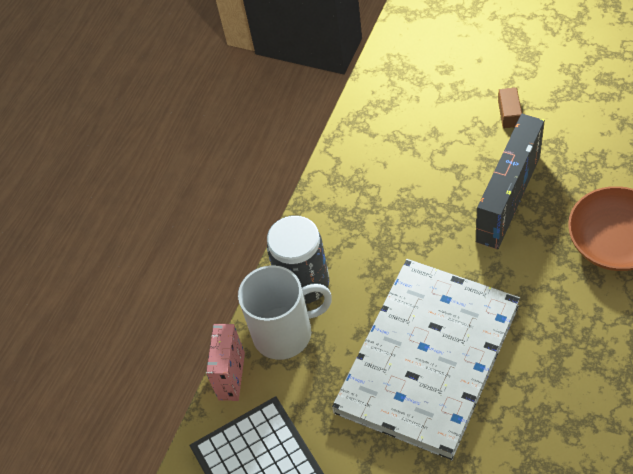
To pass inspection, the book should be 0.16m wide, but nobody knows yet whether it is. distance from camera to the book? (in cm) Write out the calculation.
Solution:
Physical size ~ 16.8 cm
Edge pixels: (370, 331), (485, 380)
Apparent size = sqrt((485 - 370)**2 + (380 - 331)**2) = 125 px
Focal length ~ 1010 px
Distance from the camera = focal length * physical size / apparent size = 1010 * 16.8 / 125 = 135.7 cm
